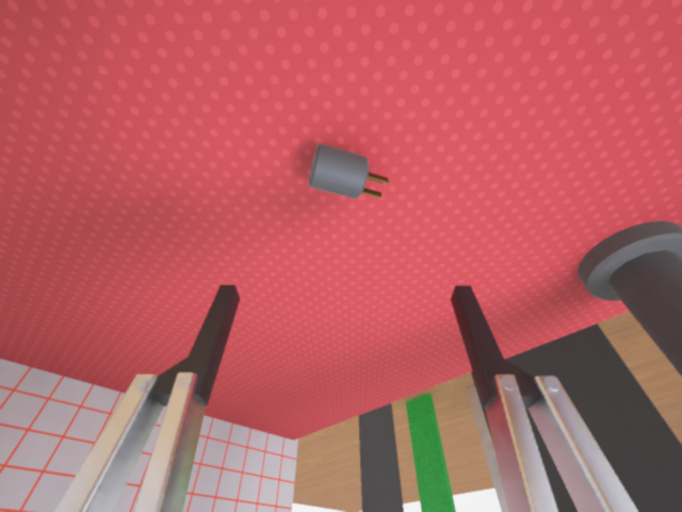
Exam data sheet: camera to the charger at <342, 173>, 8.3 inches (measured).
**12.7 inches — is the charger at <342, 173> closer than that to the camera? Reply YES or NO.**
YES

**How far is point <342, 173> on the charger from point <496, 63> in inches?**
It comes to 4.5 inches.

